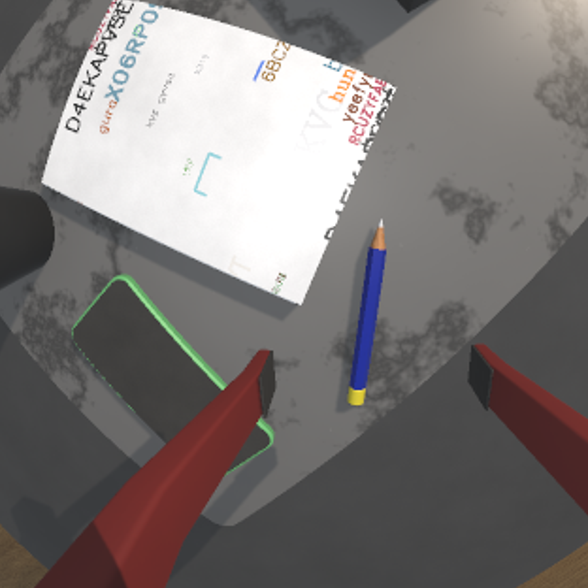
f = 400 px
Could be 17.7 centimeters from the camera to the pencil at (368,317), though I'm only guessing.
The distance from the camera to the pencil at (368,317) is 22.9 centimeters.
